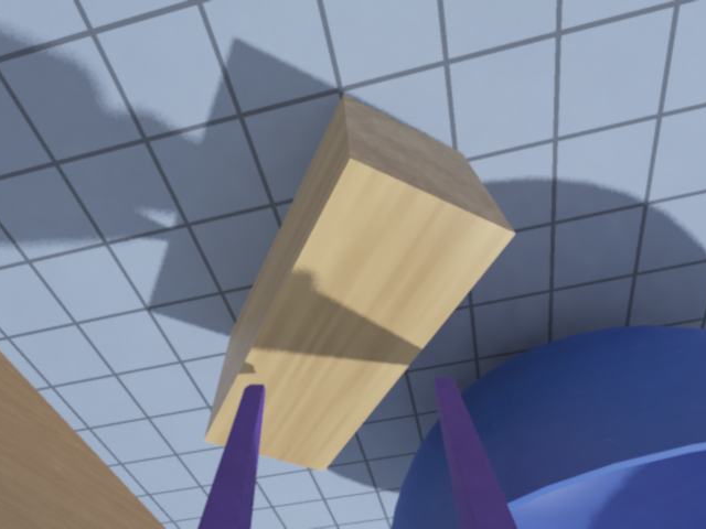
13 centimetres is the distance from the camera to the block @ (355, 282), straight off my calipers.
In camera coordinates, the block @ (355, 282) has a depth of 13 centimetres.
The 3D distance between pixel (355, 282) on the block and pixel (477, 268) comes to 3 centimetres.
